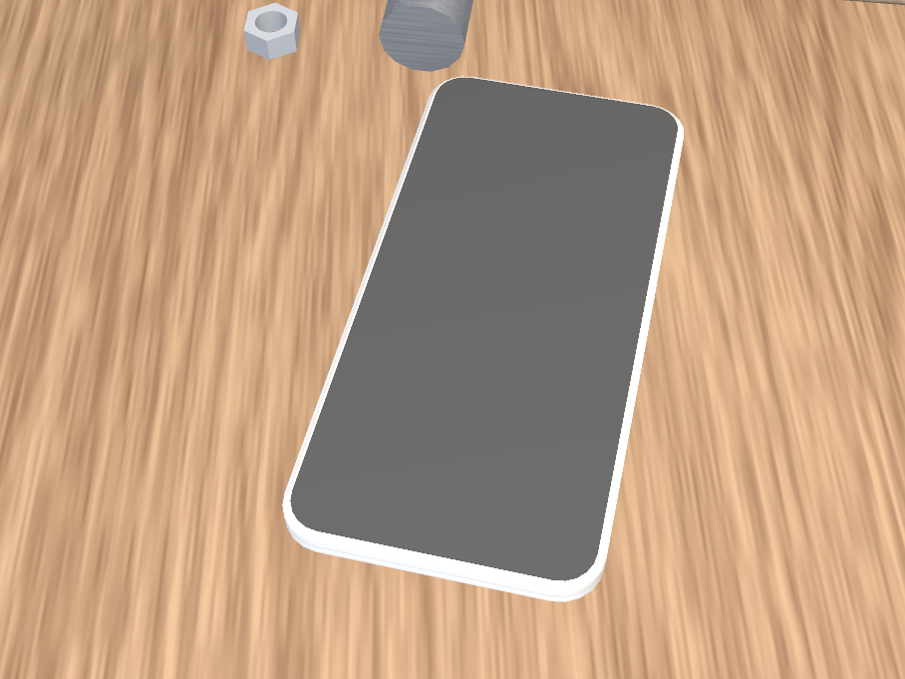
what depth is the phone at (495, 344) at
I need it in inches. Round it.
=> 14 inches
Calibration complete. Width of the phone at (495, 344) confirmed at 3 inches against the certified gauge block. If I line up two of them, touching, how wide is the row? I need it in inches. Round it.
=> 6 inches
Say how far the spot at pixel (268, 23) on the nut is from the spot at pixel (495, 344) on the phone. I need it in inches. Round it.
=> 6 inches
